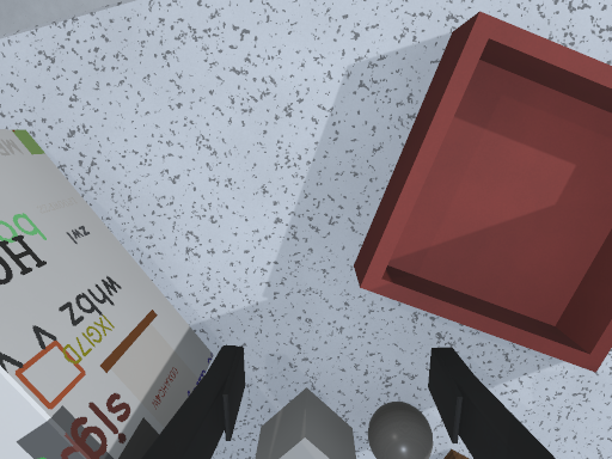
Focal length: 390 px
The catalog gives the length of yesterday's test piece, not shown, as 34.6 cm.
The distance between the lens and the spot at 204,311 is 19.3 cm.
